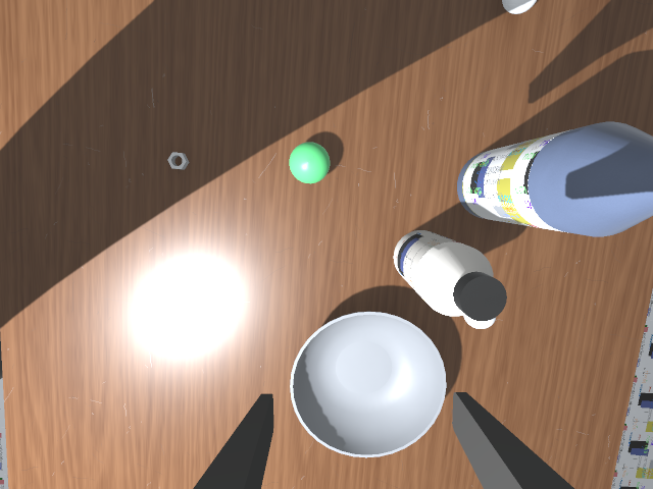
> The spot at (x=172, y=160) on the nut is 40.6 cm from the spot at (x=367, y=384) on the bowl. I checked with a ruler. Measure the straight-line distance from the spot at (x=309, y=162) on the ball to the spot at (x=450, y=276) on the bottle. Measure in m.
0.209
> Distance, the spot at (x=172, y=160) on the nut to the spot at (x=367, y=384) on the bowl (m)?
0.406
